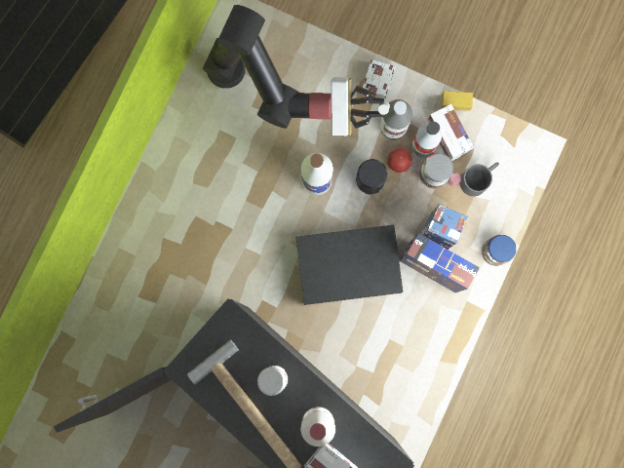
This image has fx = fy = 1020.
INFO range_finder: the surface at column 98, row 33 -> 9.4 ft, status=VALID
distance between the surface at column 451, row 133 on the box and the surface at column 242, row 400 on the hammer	2.5 ft
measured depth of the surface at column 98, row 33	9.4 ft
